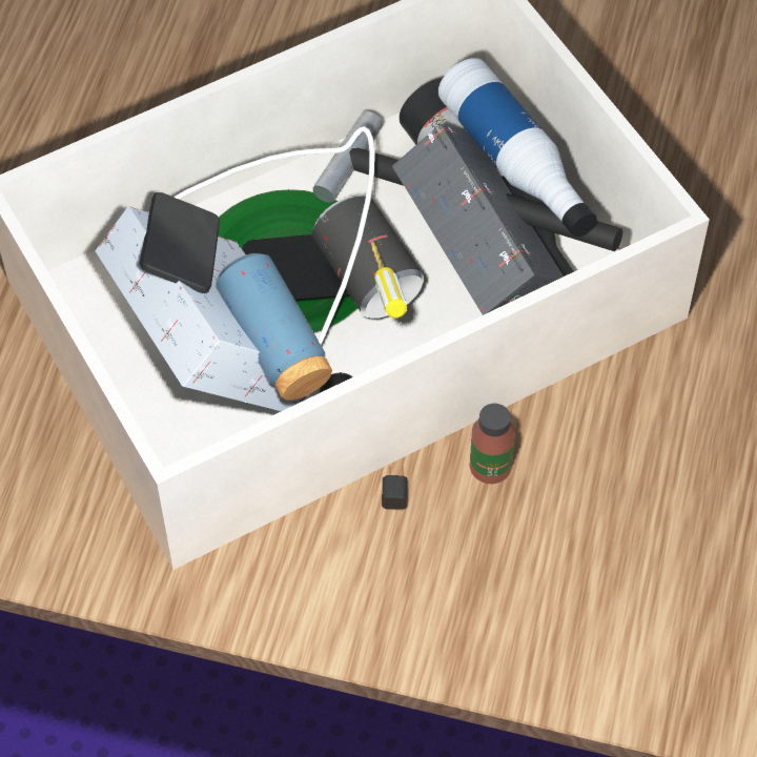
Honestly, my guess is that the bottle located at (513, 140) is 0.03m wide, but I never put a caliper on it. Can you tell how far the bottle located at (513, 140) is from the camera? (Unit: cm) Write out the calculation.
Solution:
True size ≈ 5.9 cm
Edge pixels: (497, 168), (542, 130)
Apparent size = √((542 - 497)² + (168 - 130)²) = 59 px
Focal length ≈ 2050 px
Distance from the camera = focal length · true size / apparent size = 2050 · 5.9 / 59 = 205.0 cm
